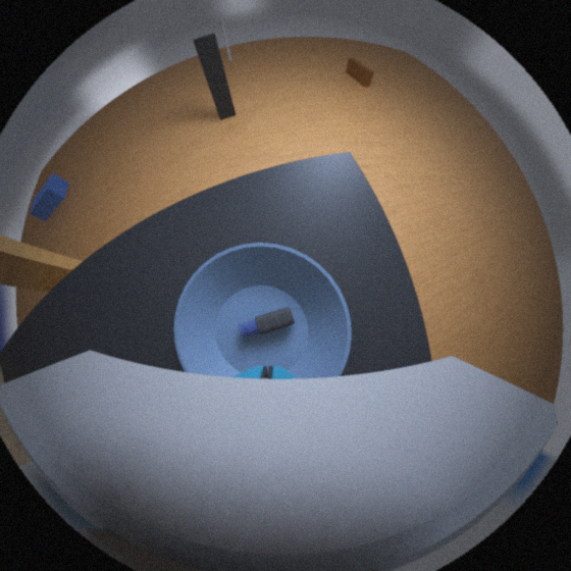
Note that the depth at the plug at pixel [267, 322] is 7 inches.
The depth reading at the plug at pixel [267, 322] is 7 inches.
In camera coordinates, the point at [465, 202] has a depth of 48.4 inches.
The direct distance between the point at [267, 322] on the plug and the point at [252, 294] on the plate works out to 1.3 inches.
